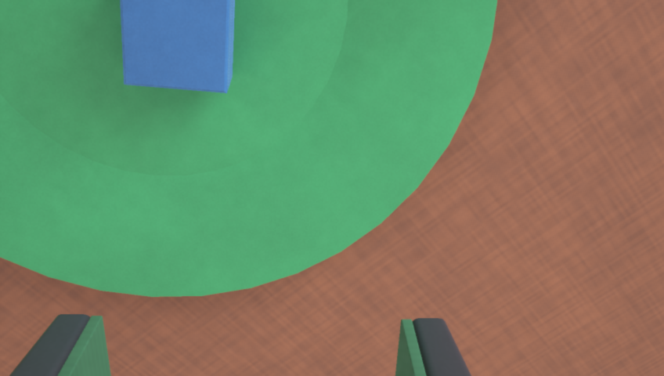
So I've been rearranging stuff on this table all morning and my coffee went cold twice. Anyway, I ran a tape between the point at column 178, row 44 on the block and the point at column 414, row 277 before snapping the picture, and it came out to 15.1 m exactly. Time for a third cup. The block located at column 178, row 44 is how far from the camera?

19.2 cm

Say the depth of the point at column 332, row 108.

22.8 cm

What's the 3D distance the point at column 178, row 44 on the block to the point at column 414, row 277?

About 15.1 cm, going by the photo. Is 15.1 m a typo?

